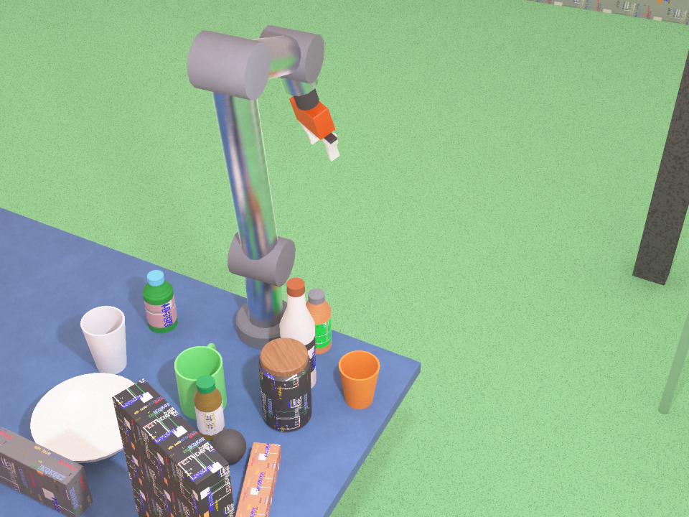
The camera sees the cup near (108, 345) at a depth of 6 ft.
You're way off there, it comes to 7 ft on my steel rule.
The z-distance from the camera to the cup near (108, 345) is 7 ft.
